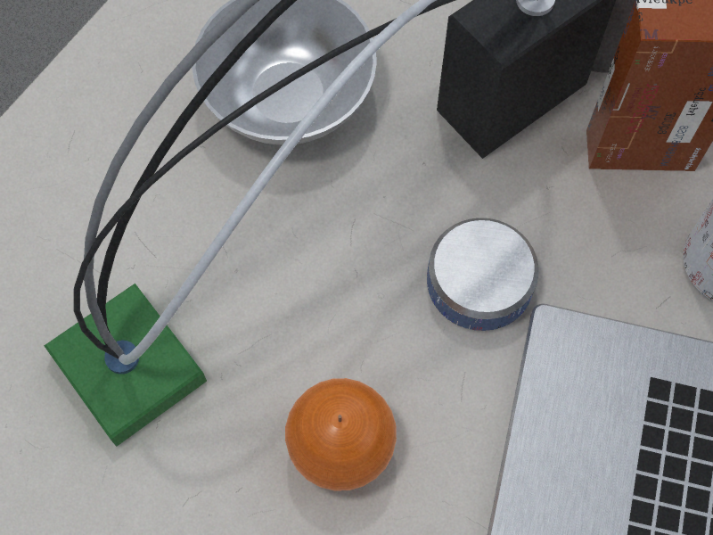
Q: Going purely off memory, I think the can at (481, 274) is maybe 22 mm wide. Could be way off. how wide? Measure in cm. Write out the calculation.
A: Distance ≈ 83.9 cm
Opposite edges: (427, 274), (537, 274)
Size in the image = 537 - 427 = 110 px
Focal length ≈ 1090 px
True size = distance · size in the image / focal length = 83.9 · 110 / 1090 = 8.5 cm
